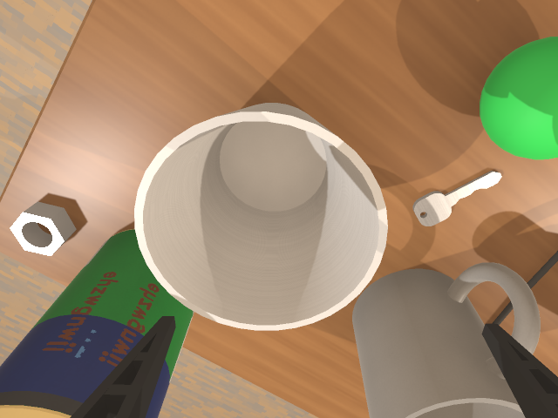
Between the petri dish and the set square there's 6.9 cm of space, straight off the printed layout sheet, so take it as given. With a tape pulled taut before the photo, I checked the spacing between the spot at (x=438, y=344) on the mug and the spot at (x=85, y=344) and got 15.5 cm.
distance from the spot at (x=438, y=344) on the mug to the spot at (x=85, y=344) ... 15.5 cm
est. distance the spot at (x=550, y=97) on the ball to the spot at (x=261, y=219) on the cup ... 14 cm
